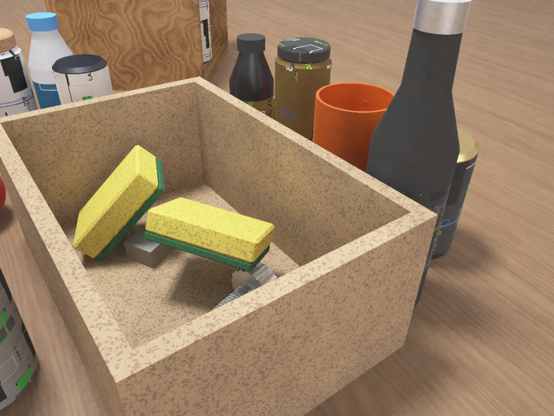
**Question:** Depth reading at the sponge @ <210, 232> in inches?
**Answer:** It's about 13.3 inches away.

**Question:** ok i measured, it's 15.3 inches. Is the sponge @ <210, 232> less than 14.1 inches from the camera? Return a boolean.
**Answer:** False

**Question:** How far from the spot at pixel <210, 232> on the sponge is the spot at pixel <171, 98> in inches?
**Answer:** I get 8.3 inches.

